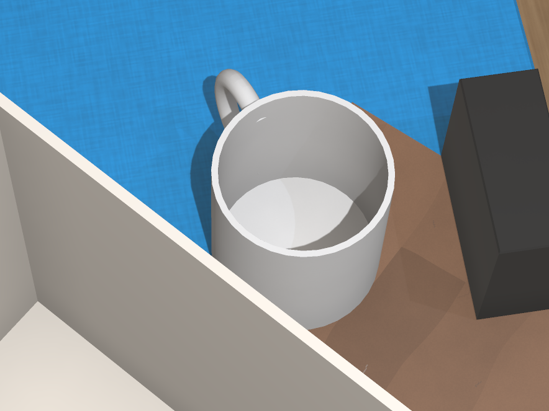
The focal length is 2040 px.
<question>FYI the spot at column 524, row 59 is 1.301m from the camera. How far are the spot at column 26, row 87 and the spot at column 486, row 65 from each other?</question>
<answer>0.291m</answer>
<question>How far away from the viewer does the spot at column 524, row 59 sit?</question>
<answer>1.301m</answer>
